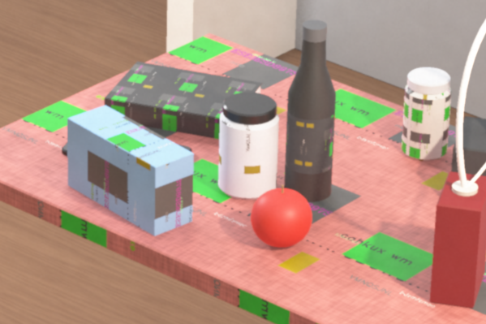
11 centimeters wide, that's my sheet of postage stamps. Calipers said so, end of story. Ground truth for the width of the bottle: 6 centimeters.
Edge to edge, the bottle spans 6 centimeters.
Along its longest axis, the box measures 19 centimeters.
